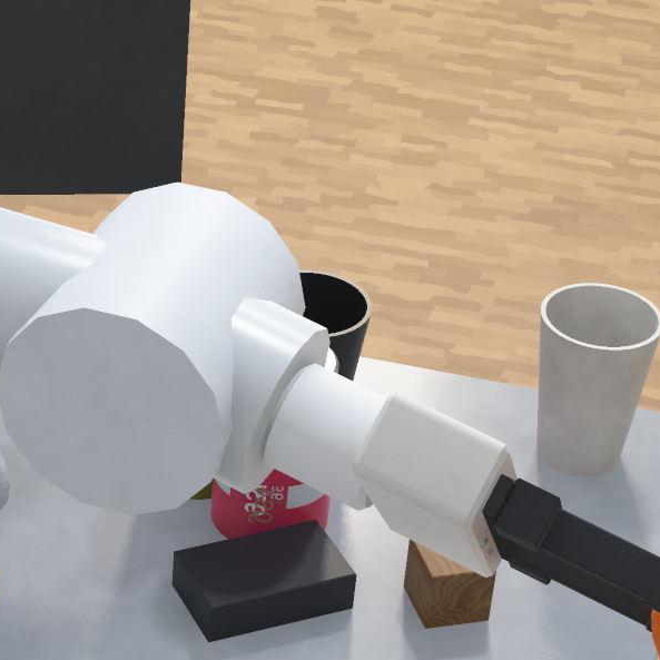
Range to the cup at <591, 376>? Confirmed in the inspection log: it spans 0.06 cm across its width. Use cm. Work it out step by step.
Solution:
0.06 cm can't be right, so I'll go by the picture.
Real size ≈ 6.4 cm
Opposite edges: (538, 378), (644, 381)
Apparent size = √((644 − 538)² + (381 − 378)²) = 106 px
Focal length ≈ 2410 px
Depth = focal length × real size ÷ apparent size = 2410 × 6.4 ÷ 106 = 145.5 cm
